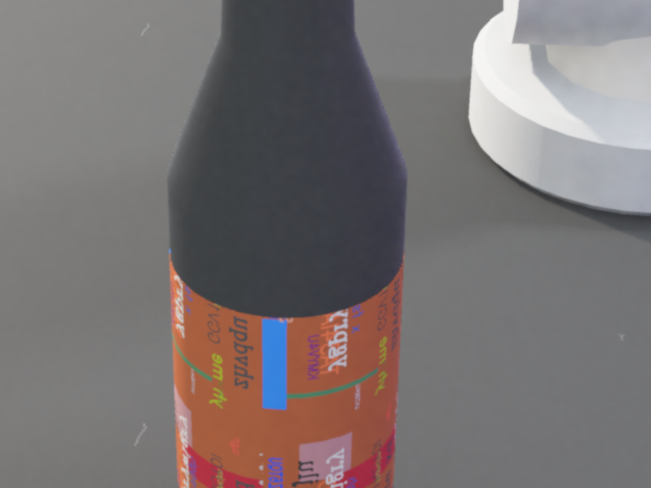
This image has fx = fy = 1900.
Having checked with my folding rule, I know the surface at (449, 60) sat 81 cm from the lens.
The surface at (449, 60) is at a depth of 81 cm.
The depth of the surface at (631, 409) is 61.9 cm.
